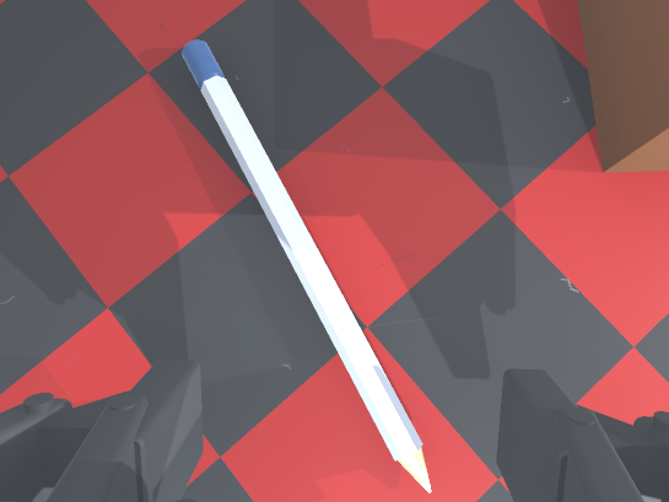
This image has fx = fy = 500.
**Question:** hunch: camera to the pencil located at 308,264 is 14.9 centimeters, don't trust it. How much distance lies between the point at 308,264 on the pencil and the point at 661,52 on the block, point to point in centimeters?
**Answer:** approximately 9.5 centimeters

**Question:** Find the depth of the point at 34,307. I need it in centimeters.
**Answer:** approximately 13.5 centimeters

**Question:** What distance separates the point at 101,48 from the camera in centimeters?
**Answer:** approximately 14.9 centimeters

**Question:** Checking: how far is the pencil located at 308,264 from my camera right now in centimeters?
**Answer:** approximately 12.7 centimeters

